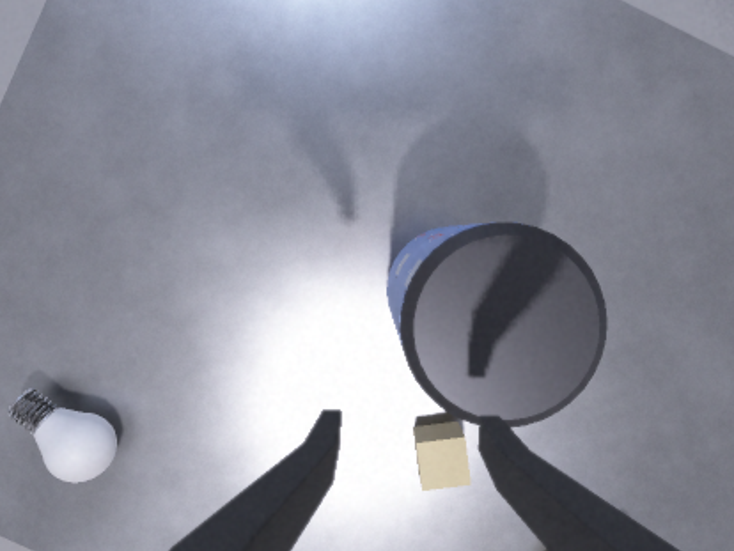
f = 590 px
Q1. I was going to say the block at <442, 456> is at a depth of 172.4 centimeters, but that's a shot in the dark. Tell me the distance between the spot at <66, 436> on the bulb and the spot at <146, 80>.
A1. I'd say 17.8 centimeters.

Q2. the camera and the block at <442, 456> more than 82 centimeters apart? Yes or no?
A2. no

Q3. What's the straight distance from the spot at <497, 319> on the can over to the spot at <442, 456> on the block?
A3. Roughly 12.7 centimeters in a straight line.

